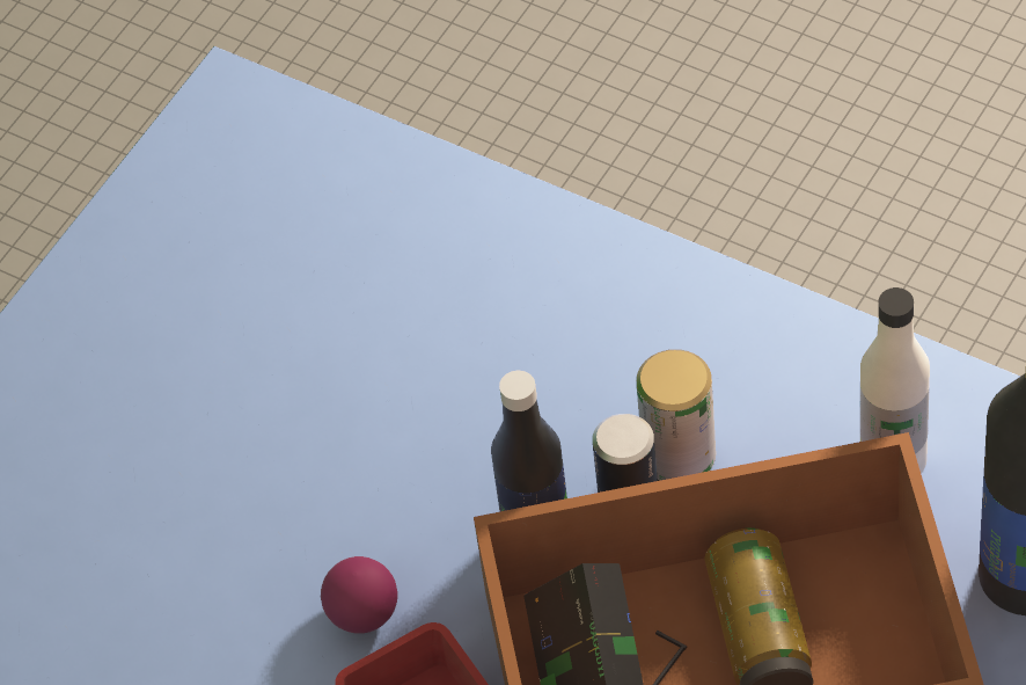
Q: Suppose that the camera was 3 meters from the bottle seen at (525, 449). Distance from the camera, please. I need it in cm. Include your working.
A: Distance from the camera = 300.0 cm, as given
There's nothing to calculate: the depth is 300.0 cm.
